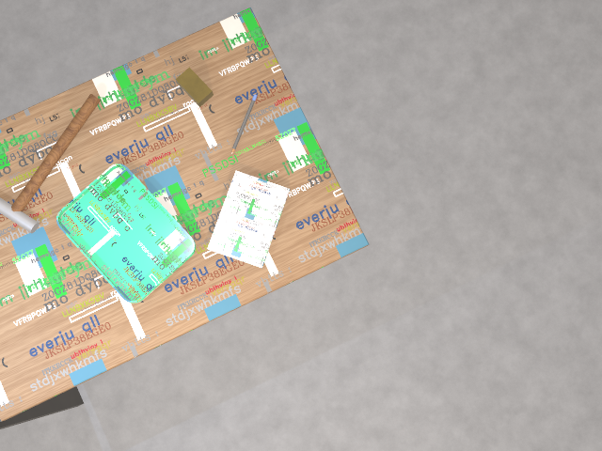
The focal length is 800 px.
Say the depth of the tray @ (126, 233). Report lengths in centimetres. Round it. About 166 centimetres.
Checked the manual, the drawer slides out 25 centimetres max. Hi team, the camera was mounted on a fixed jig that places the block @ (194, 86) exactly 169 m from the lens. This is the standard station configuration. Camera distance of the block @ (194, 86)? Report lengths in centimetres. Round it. 169 m can't be right. It looks like about 169 centimetres.
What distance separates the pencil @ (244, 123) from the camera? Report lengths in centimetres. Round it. It's roughly 170 centimetres from the lens.
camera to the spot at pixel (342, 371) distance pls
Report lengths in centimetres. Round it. 229 centimetres, roughly.
